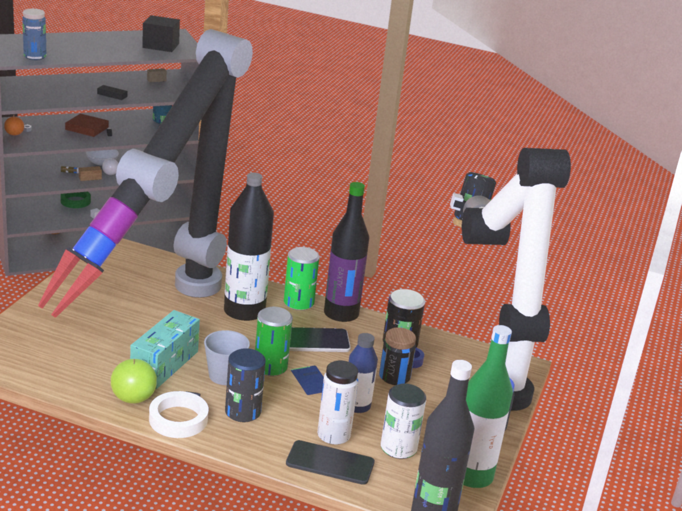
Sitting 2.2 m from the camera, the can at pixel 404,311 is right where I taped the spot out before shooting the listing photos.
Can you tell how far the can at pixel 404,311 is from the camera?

According to the information above, 2.2 m.

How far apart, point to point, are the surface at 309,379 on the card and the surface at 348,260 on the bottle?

Straight line: 0.27 m.

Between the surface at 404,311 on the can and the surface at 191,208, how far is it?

I get 0.49 m.

